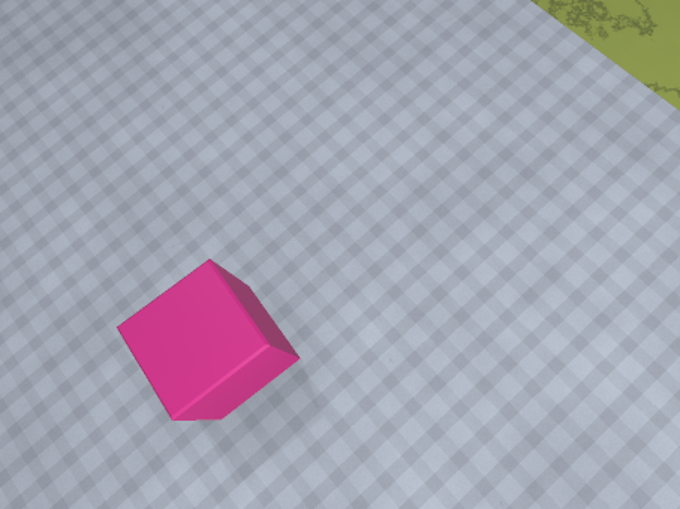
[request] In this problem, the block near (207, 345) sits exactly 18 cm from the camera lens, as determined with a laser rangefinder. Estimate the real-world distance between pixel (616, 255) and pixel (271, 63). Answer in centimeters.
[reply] 20.4 cm
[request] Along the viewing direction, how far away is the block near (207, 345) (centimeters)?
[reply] According to the information above, 18 cm.
